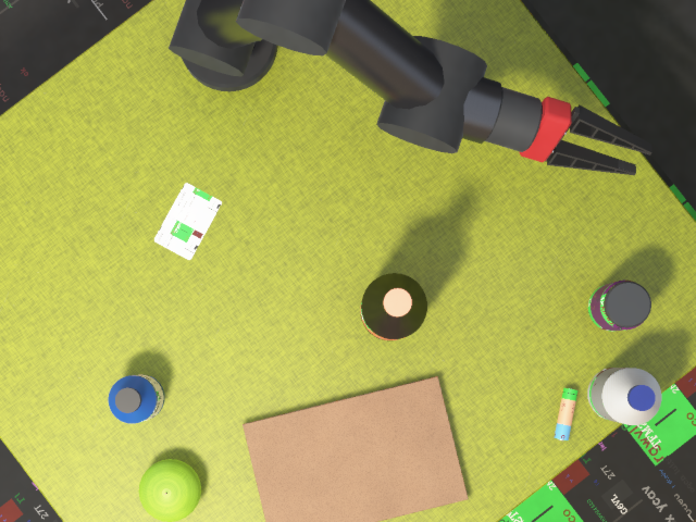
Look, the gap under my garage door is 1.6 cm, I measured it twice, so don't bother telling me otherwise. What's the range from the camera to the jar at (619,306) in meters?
1.74 m

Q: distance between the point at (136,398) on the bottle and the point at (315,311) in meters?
0.27 m

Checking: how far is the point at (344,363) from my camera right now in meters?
1.85 m

